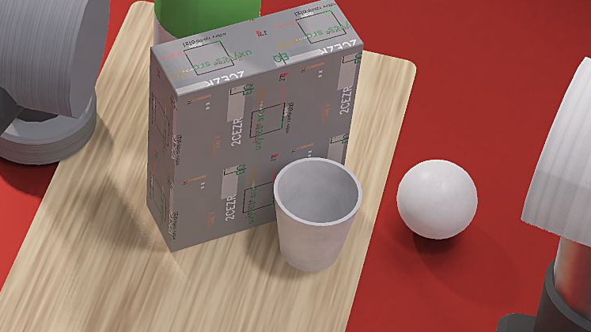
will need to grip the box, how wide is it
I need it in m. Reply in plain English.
Edge to edge, the box spans 0.17 m.

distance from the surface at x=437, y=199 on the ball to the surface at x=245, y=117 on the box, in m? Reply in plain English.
The surface at x=437, y=199 on the ball and the surface at x=245, y=117 on the box are 0.19 m apart.

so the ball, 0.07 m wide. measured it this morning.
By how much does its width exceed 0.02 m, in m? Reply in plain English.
Going by the figure you gave, it's 0.05 m.

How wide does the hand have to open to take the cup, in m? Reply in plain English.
The physical width of the cup comes out to 0.08 m.

